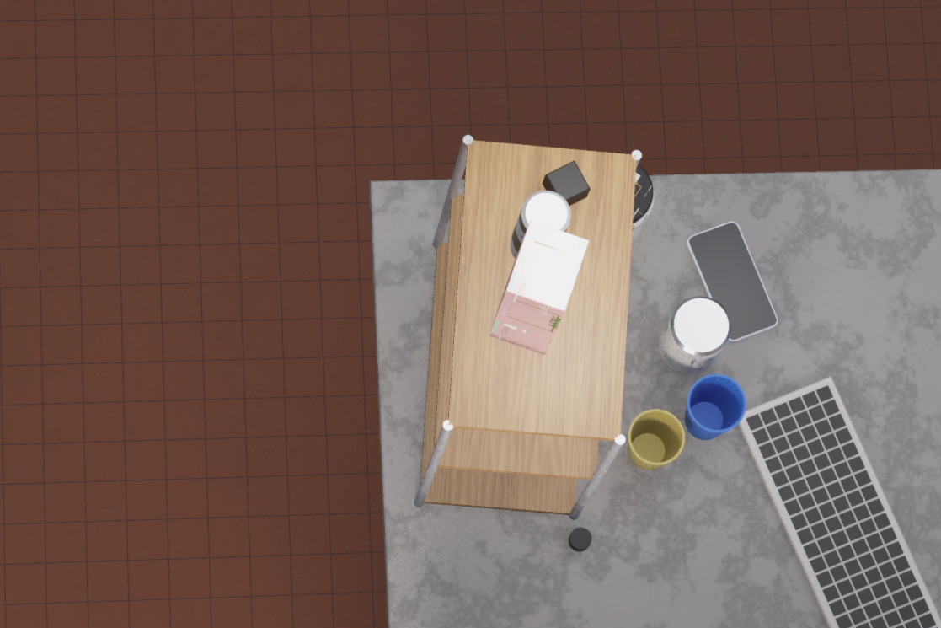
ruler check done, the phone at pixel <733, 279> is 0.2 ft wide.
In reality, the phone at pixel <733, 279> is 0.2 ft wide.
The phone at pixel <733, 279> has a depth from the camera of 12.8 ft.
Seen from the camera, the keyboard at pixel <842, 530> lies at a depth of 12.6 ft.
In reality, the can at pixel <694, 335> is 0.2 ft wide.
